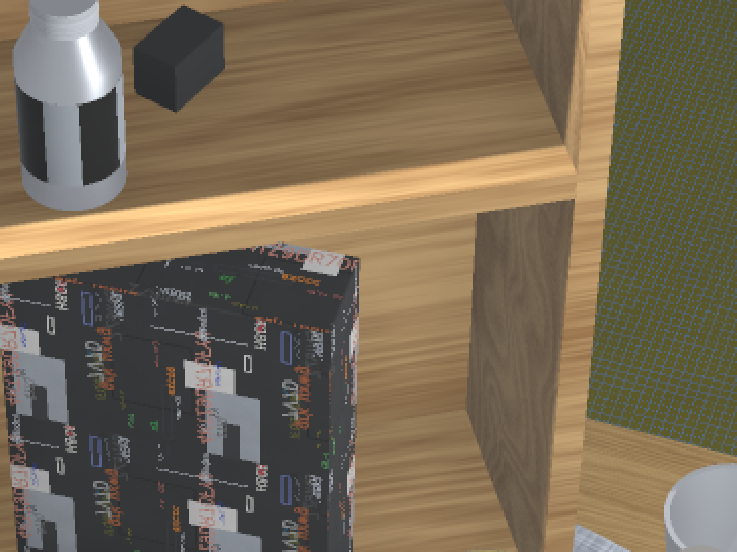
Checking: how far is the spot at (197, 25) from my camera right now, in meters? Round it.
approximately 1.5 meters
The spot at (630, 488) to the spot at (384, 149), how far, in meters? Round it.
approximately 0.4 meters
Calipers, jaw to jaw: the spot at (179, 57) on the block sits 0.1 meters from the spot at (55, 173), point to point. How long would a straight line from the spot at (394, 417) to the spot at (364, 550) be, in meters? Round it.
approximately 0.1 meters
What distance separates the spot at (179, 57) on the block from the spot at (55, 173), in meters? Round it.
0.1 meters
